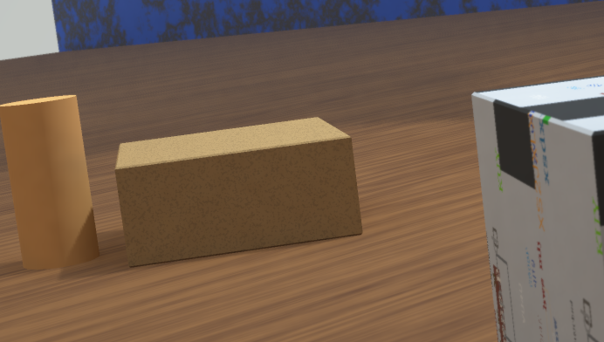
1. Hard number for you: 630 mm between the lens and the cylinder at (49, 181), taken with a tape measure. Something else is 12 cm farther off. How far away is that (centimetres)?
75 cm
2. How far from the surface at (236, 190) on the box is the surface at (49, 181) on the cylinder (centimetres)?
9 cm
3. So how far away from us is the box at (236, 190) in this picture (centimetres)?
61.3 cm
